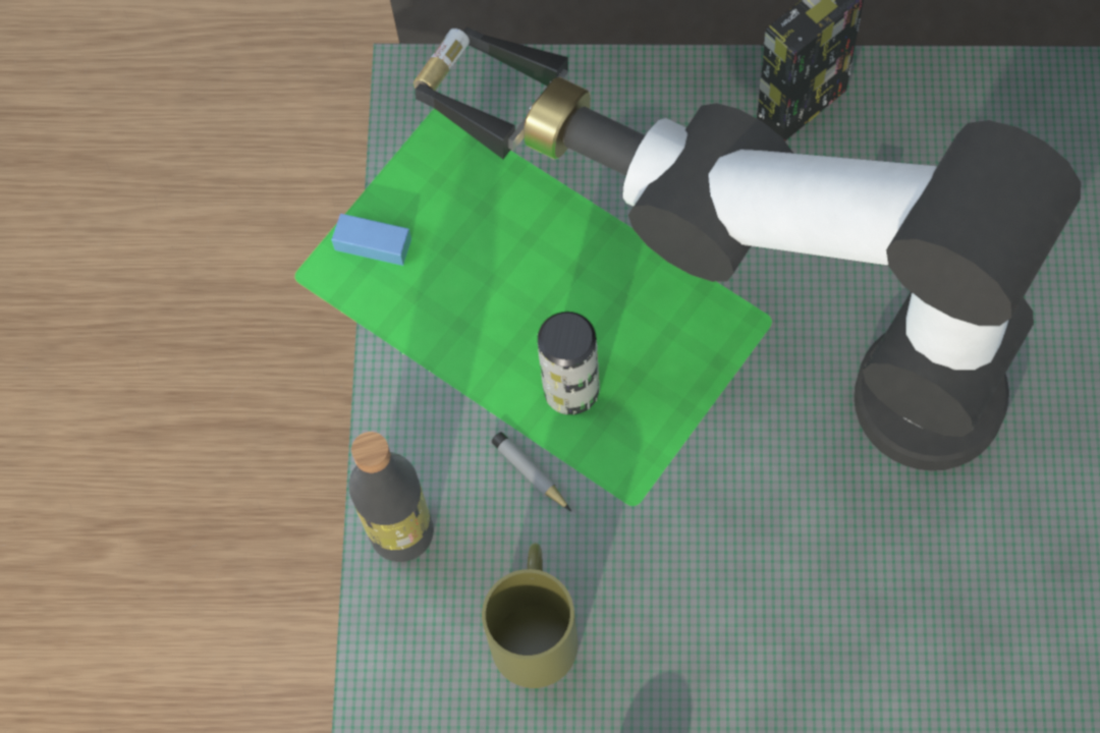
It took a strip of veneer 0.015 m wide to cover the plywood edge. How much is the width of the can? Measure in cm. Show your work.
Distance from the camera ≈ 180.1 cm
Edges: (539, 365), (597, 361)
Size in the image = √((597 - 539)² + (365 - 361)²) = 58 px
Focal length ≈ 2020 px
Physical size = distance from the camera × size in the image / focal length = 180.1 × 58 / 2020 = 5.2 cm
